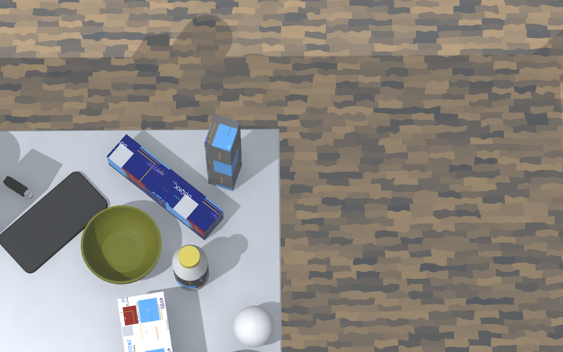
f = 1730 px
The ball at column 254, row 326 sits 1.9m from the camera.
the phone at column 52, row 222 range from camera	1.97m
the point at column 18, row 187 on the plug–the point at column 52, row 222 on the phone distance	0.06m
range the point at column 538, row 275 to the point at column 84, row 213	0.96m
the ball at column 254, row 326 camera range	1.9m
